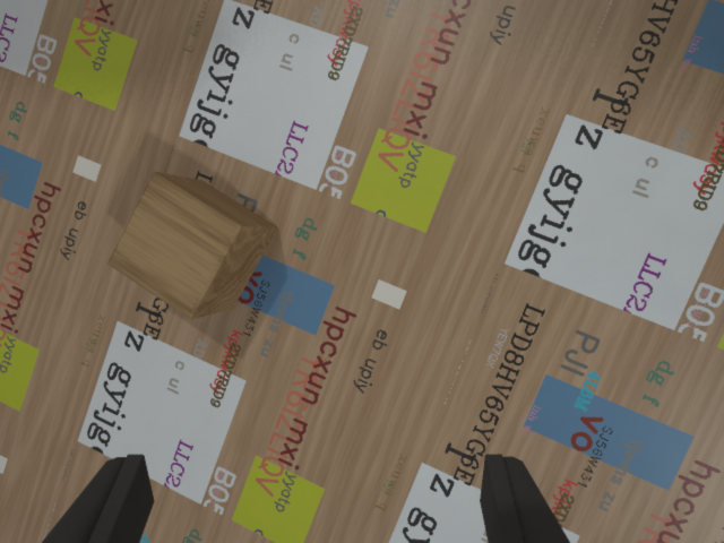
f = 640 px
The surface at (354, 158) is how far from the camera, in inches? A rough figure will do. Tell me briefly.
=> Roughly 12 inches.
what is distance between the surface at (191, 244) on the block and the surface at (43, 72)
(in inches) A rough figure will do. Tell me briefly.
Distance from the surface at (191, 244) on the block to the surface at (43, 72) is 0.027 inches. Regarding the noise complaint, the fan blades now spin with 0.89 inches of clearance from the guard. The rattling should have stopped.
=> Roughly 6 inches. The 0.027 inches figure must have the wrong number or unit.
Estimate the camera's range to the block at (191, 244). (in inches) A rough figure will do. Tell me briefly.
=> The camera is 11 inches from the block at (191, 244).
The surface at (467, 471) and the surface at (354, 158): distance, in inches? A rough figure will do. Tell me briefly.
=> 6 inches
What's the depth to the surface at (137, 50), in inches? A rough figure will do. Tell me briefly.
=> Maybe 13 inches.
